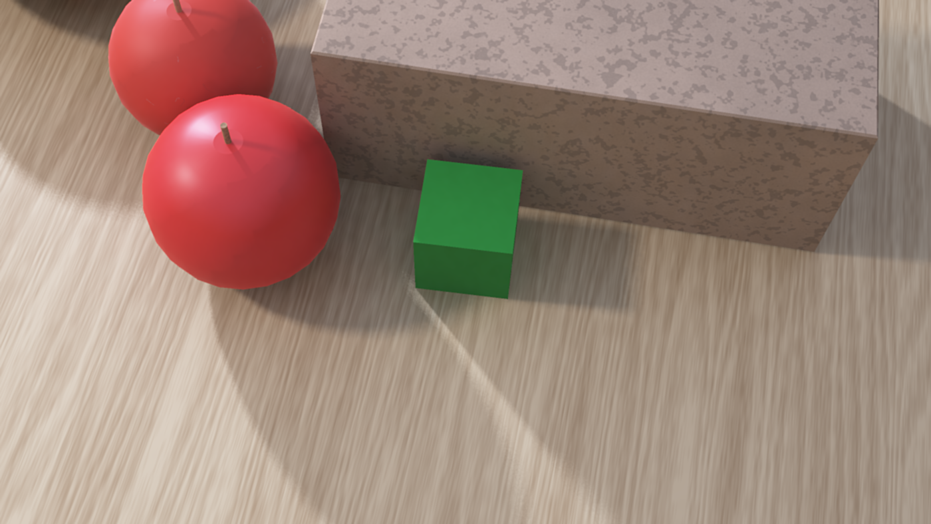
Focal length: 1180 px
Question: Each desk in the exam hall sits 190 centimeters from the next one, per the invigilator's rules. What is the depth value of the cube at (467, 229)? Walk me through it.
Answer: Physical size ≈ 3.8 cm
Opposite edges: (416, 222), (515, 234)
Apparent size = √((515 - 416)² + (234 - 222)²) = 100 px
Depth = focal length · physical size / apparent size = 1180 · 3.8 / 100 = 44.8 cm
